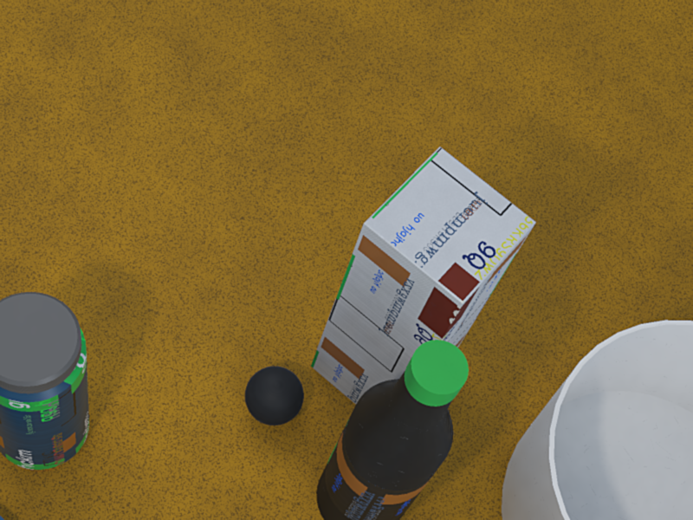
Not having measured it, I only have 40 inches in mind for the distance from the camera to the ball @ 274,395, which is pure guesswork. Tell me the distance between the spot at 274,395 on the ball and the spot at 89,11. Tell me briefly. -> They're about 14.2 inches apart.
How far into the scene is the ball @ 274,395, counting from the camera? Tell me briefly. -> I'd estimate 32.5 inches.
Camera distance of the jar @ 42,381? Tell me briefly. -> Approximately 27.1 inches.
